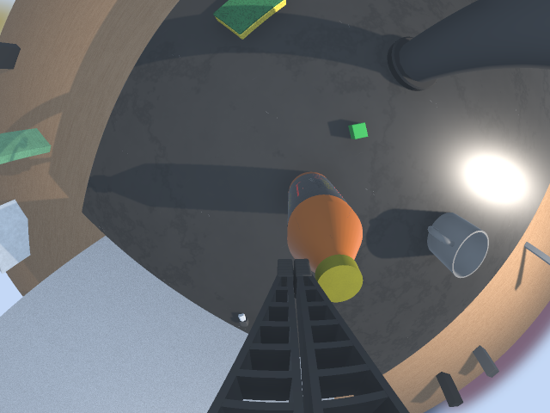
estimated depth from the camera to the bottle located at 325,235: 0.16m.
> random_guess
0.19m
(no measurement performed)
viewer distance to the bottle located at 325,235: 0.16m.
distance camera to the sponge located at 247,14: 0.24m.
